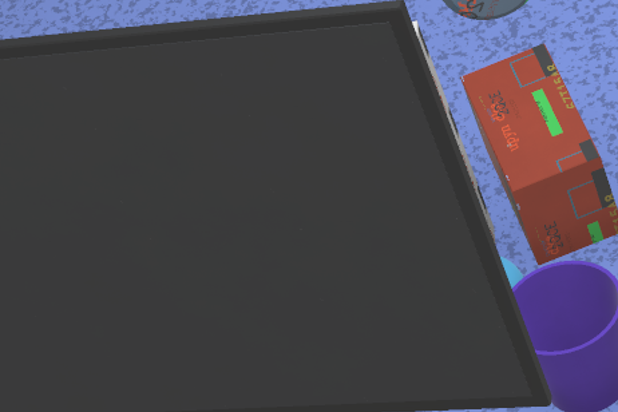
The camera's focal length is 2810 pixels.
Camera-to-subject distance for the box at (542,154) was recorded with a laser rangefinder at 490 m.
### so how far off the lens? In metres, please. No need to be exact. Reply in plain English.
I think there's been a mix-up: it looks like 1.9 m, not 490 m.

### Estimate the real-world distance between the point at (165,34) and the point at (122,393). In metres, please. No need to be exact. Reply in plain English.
It's about 0.3 m.

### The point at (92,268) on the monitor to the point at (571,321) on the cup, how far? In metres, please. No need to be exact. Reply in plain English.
Roughly 0.3 m.

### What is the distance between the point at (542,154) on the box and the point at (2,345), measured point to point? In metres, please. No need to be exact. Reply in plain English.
They're about 0.4 m apart.

